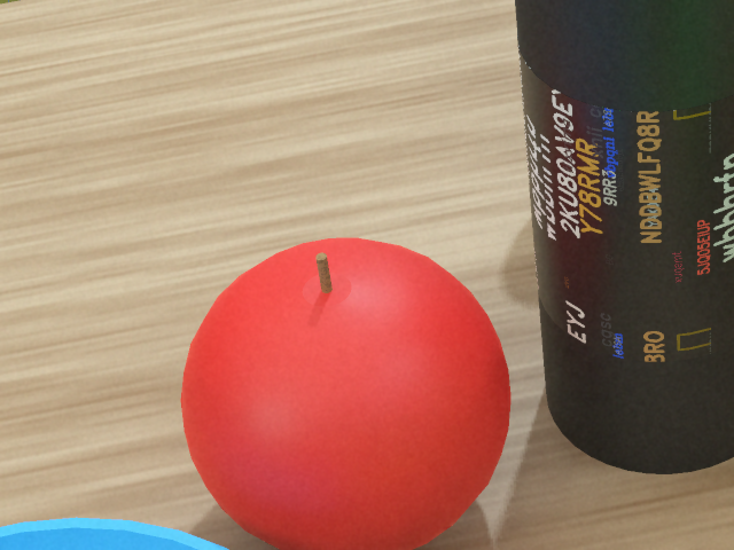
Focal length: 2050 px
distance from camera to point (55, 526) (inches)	18.6
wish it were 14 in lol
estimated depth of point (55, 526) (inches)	18.6
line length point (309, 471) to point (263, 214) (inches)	6.2
